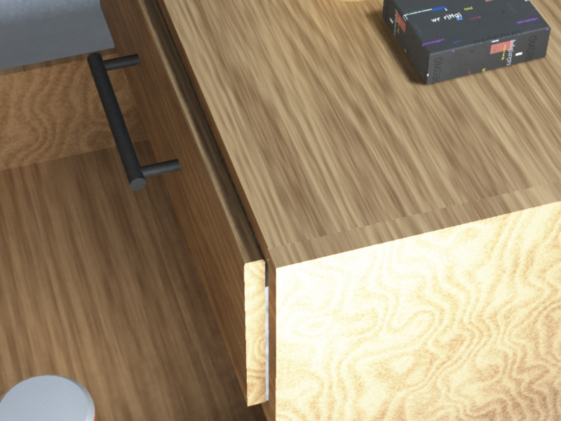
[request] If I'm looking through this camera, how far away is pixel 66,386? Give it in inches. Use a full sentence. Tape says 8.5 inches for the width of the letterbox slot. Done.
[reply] Along the camera's viewing axis, pixel 66,386 is 34.6 inches out.
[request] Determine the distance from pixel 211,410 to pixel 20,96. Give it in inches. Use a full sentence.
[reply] Pixel 211,410 and pixel 20,96 are 12.8 inches apart.
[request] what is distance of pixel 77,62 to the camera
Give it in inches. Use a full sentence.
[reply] Along the camera's viewing axis, pixel 77,62 is 44.7 inches out.
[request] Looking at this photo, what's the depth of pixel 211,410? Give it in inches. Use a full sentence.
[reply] In camera coordinates, pixel 211,410 has a depth of 39.9 inches.
